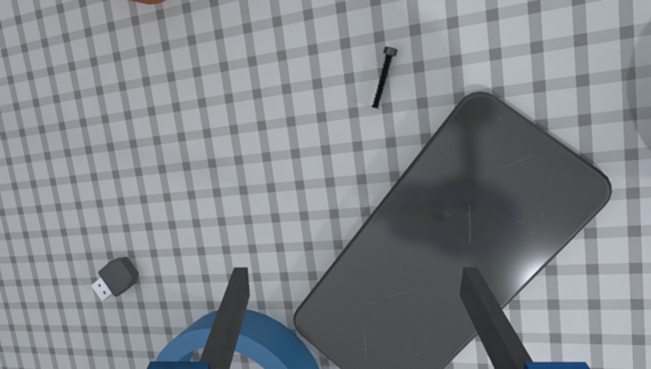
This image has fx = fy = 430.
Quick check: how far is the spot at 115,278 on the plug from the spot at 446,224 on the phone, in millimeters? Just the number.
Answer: 190
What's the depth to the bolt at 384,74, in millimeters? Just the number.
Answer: 191
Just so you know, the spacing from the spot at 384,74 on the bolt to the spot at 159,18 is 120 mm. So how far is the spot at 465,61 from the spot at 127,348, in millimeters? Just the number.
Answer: 247
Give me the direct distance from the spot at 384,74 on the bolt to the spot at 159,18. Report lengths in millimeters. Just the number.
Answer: 120
